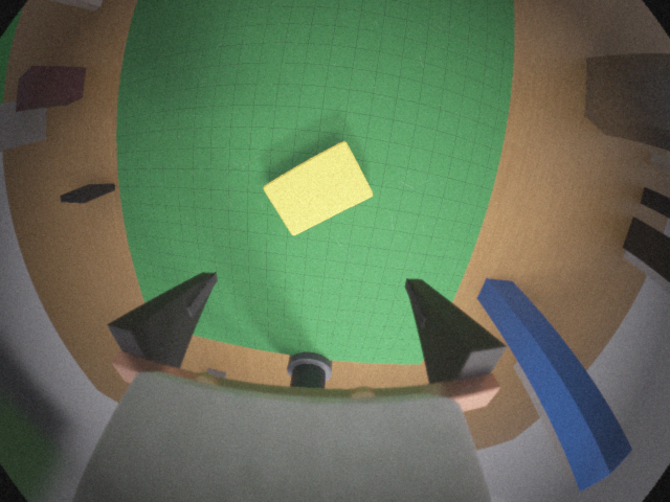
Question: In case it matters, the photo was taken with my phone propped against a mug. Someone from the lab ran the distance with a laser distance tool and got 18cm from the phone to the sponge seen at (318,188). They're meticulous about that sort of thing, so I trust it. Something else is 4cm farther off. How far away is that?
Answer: 22cm

